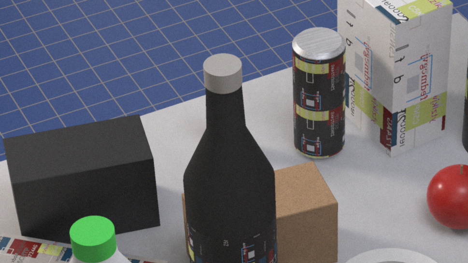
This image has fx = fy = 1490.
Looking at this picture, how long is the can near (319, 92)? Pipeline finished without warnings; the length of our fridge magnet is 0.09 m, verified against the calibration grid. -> 0.14 m
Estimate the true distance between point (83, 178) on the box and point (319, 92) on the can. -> 0.25 m
